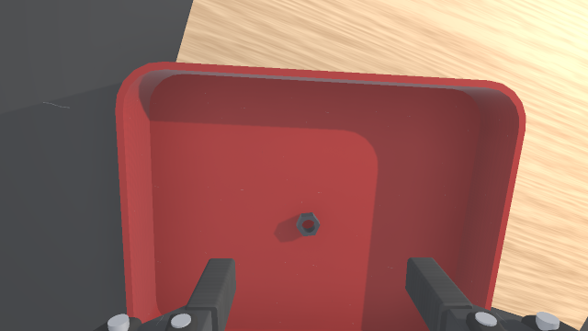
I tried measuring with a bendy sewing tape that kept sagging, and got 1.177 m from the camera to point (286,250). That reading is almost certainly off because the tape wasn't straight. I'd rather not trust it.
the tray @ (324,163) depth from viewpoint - 0.205 m.
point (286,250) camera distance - 0.216 m.
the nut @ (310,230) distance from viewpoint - 0.21 m.
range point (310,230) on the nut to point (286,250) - 0.022 m.
